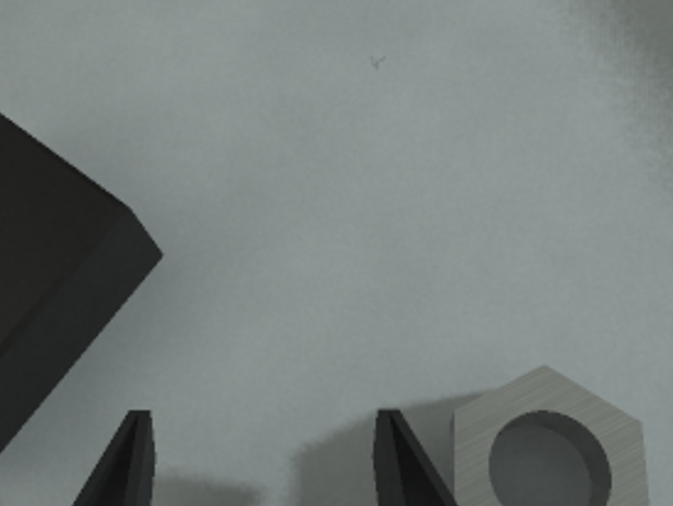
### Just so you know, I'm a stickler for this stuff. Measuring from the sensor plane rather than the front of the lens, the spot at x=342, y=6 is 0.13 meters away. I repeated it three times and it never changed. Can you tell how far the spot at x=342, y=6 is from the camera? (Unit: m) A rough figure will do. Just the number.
0.13

